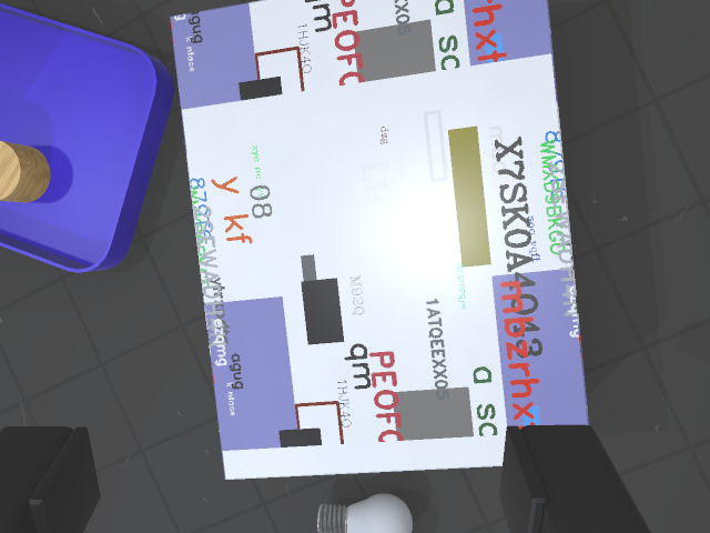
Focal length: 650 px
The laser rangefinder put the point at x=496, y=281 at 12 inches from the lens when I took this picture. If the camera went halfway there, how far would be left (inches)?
6 inches

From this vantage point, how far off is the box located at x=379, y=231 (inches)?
12.3 inches

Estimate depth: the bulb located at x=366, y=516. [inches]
14.7 inches

